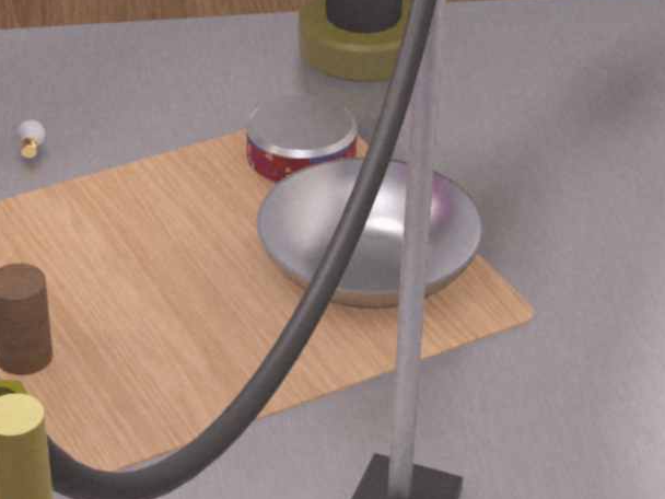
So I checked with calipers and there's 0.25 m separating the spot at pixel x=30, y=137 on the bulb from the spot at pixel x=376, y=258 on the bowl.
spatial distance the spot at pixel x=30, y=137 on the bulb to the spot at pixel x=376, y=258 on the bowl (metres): 0.25
